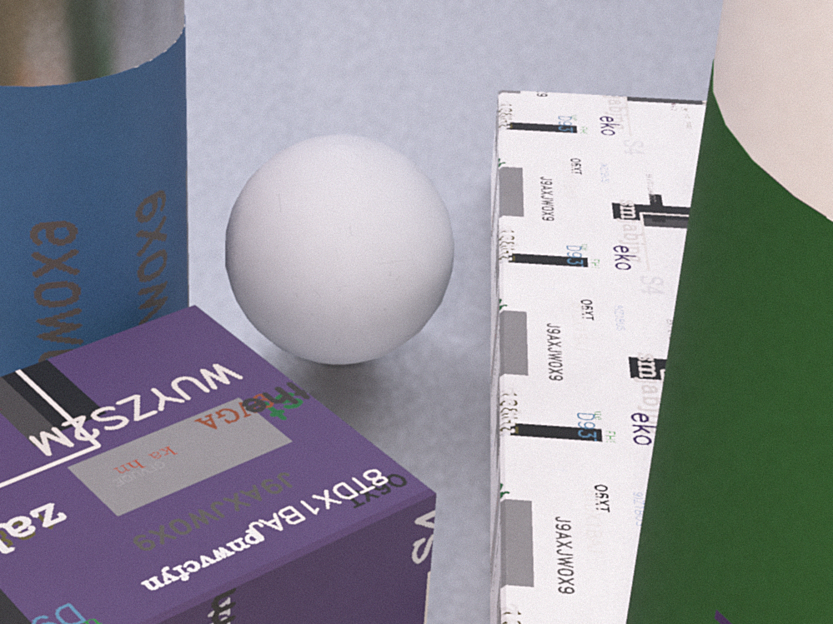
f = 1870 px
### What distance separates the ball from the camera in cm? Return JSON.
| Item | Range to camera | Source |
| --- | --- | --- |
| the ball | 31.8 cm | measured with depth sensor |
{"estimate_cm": 31.8}

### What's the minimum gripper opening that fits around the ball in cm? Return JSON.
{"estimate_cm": 4}

